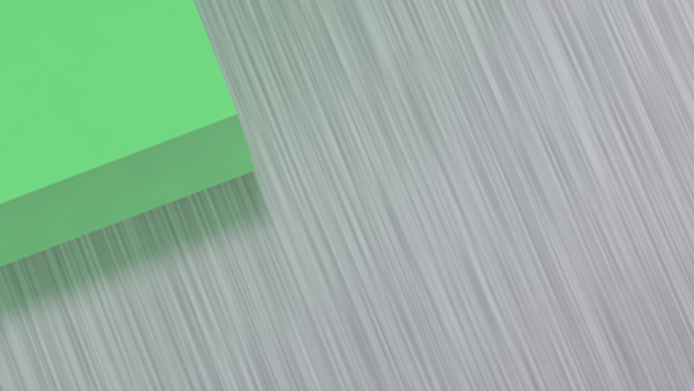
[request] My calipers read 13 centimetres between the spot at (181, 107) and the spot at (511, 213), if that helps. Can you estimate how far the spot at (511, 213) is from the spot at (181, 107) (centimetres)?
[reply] 13
